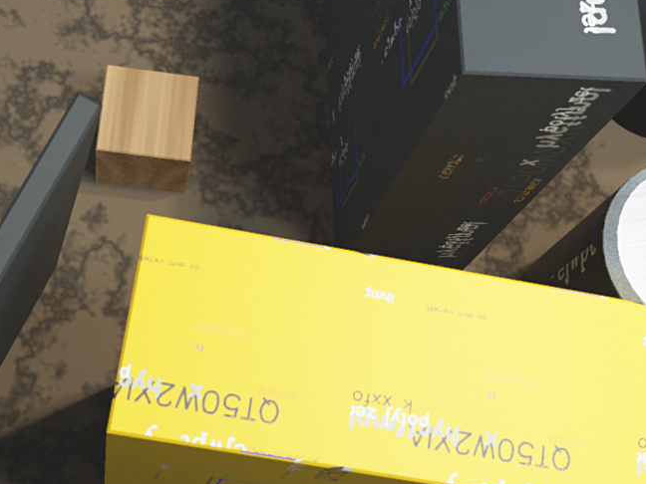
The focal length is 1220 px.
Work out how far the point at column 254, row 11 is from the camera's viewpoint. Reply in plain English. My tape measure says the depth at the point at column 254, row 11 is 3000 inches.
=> That 3000 inches doesn't fit this picture. I'd estimate 23 inches.
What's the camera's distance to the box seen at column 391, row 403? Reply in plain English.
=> 12.4 inches, roughly.
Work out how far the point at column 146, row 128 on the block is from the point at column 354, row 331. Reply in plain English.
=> Estimated: 8.7 inches.
